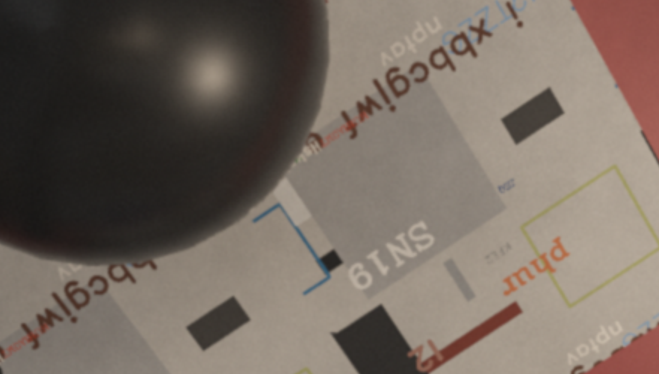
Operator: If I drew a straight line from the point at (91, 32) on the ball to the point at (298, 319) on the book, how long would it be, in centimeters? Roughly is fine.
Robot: Approx. 9 cm
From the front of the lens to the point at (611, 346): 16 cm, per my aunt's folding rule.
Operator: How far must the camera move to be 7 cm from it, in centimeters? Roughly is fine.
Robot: 9 cm
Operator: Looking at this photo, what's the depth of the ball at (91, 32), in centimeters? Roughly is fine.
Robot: Approx. 7 cm
